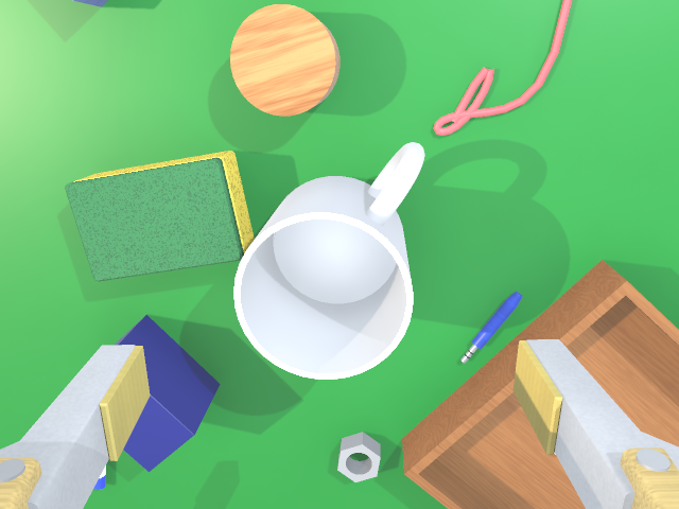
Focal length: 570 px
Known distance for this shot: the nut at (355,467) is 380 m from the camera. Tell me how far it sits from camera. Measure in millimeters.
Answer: 380 m can't be right. It looks like about 375 millimeters.
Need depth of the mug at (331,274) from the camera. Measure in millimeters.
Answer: 338 millimeters.
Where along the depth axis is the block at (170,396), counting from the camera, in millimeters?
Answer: 324 millimeters.
